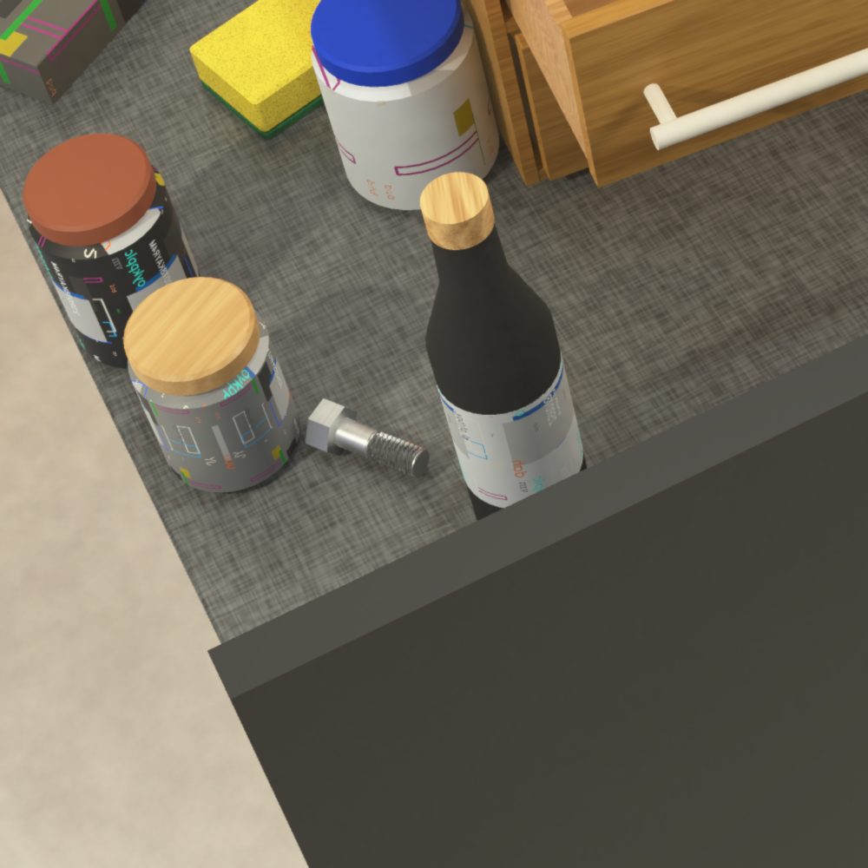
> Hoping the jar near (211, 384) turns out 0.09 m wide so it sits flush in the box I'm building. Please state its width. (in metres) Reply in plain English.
It's about 0.07 m across.
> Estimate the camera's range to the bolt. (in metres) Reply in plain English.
I'd estimate 1.33 m.
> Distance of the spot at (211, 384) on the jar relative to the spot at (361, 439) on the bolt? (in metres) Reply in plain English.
Around 0.09 m, point to point.
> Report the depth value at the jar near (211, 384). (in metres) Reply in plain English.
1.28 m from the camera.
